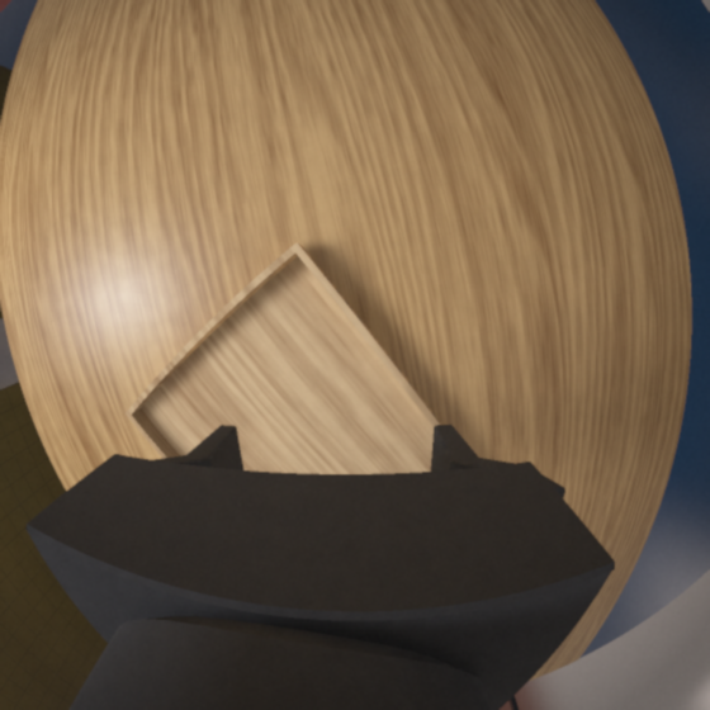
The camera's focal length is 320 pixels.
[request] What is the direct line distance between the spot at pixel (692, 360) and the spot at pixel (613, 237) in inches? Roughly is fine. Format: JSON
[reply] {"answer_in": 79}
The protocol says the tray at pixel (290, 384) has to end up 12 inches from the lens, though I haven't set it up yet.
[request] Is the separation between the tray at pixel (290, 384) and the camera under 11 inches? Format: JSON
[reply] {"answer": true}
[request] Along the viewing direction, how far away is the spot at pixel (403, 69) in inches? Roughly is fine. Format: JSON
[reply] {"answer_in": 5}
